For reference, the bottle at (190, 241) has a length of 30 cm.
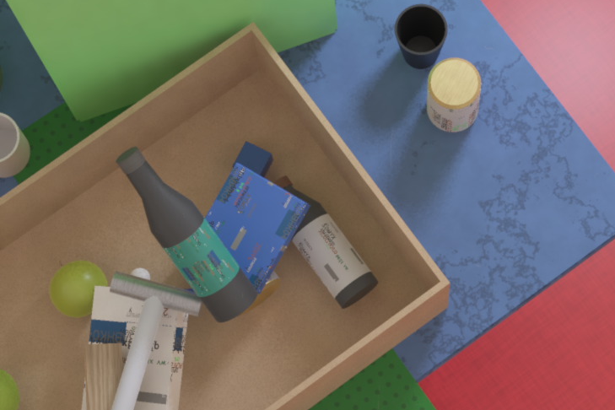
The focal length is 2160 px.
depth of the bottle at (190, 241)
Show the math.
True size = 30.0 cm (from the question)
Opposite edges: (125, 152), (240, 312)
Size in pixels = √((240 − 125)² + (312 − 152)²) = 197 px
Depth = focal length × true size / size in pixels = 2160 × 30.0 / 197 = 328.9 cm
